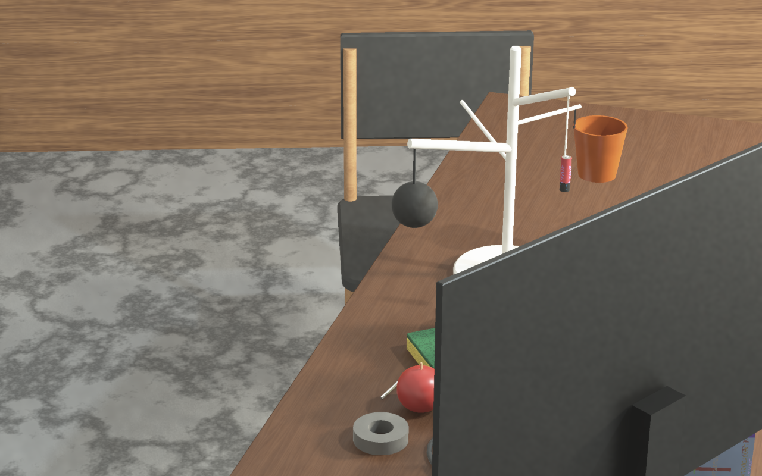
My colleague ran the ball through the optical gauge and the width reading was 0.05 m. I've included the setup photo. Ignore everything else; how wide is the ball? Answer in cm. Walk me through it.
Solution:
Actual size = 5.0 cm (from the question)
There's nothing to calculate: the width is 5.0 cm.
